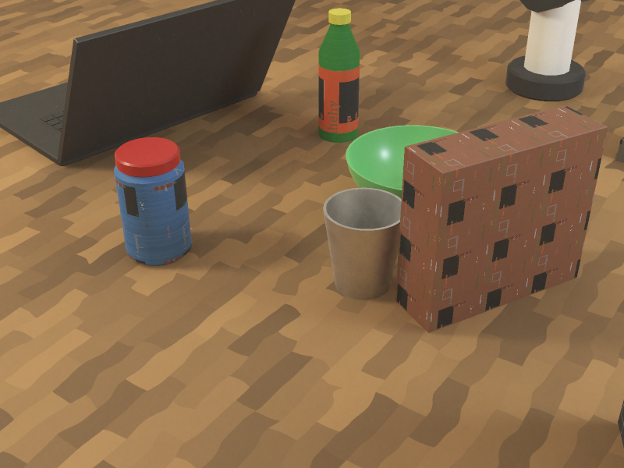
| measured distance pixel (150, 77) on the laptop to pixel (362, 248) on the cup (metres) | 0.442 |
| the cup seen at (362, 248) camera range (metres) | 0.81 |
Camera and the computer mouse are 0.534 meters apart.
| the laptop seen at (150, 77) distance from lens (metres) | 1.086 |
